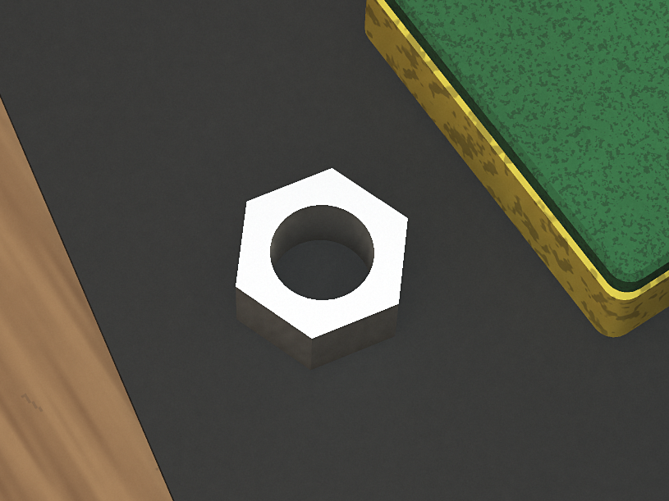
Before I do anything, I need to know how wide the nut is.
2.6 cm.
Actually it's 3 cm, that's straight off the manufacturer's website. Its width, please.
3 cm.
